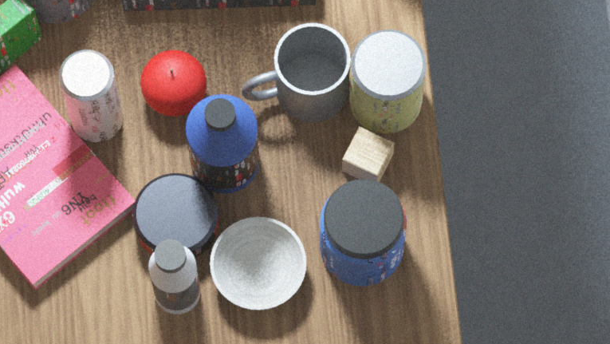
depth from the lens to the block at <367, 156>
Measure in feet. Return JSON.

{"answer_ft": 8}

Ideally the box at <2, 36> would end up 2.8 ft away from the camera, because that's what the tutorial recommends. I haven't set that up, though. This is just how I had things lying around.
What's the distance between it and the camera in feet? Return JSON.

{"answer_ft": 8}

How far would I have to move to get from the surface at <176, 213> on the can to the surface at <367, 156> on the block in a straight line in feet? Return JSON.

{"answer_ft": 0.7}

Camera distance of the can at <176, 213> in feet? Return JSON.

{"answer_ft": 8}

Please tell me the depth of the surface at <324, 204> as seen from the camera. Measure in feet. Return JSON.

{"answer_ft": 7.8}

